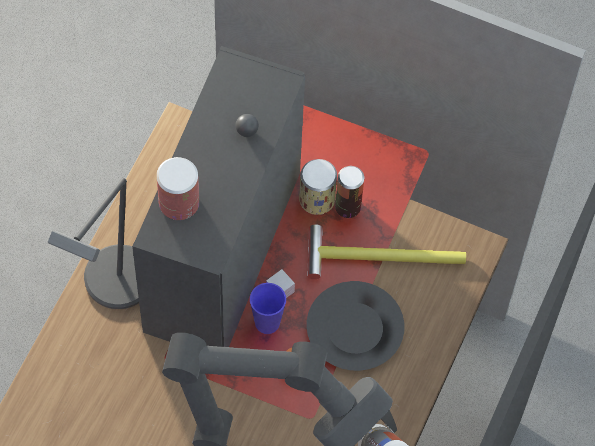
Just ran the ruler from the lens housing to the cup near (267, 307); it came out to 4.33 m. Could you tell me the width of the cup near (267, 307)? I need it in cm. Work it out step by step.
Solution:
Depth: about 433.0 cm (from the question)
Edge pixels: (251, 308), (283, 308)
Size in pixels = 283 - 251 = 32 px
Focal length: about 1900 px
True size = depth * size in pixels / focal length = 433.0 * 32 / 1900 = 7.3 cm
